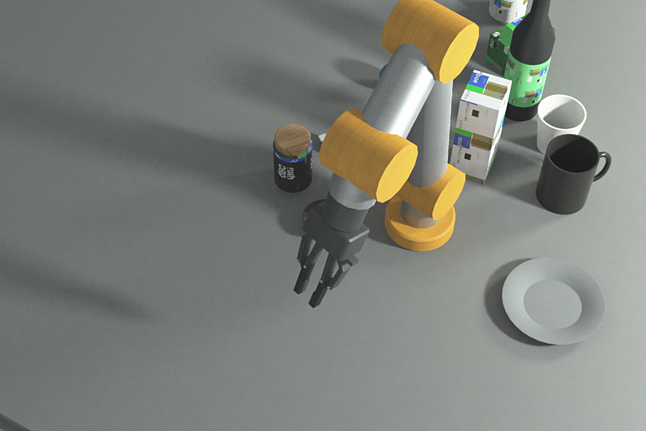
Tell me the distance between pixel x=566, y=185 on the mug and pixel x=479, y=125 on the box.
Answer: Approx. 0.6 ft
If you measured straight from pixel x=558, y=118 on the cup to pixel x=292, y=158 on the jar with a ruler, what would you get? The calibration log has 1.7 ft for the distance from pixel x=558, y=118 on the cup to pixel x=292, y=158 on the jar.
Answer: 1.7 ft
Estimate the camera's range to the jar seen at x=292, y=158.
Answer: Approx. 6.1 ft
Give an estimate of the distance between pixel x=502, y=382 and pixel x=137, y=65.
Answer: Approx. 3.1 ft
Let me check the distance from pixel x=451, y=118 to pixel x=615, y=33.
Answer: Approx. 1.4 ft
